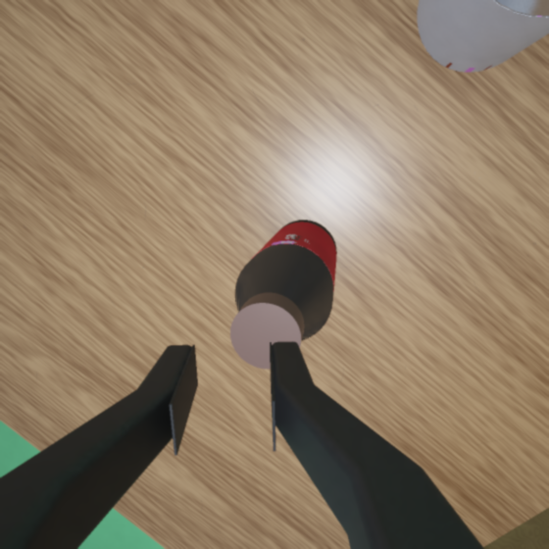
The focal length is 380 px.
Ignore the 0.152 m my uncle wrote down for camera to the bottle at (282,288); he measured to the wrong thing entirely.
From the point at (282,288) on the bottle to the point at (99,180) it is 0.227 m.
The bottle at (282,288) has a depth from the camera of 0.173 m.
